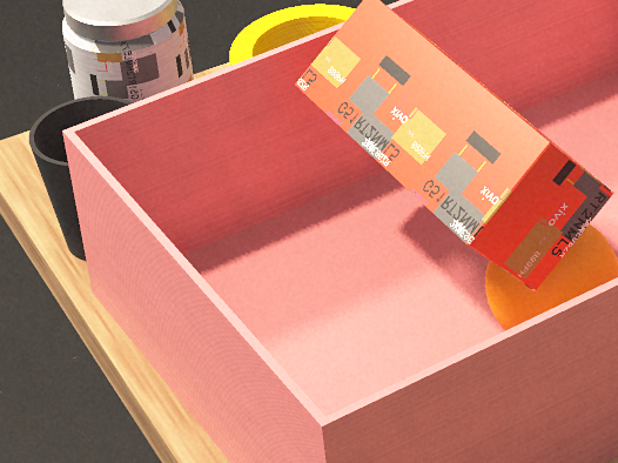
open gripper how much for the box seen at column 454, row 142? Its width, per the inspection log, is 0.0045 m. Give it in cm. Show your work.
0.0045 m can't be right, so I'll go by the picture.
Distance from the camera ≈ 126.9 cm
Endpoints: (410, 192), (492, 93)
Span in the image = √((492 - 410)² + (192 - 93)²) = 129 px
Focal length ≈ 2320 px
Real span = distance from the camera · span in the image / focal length = 126.9 · 129 / 2320 = 7.1 cm
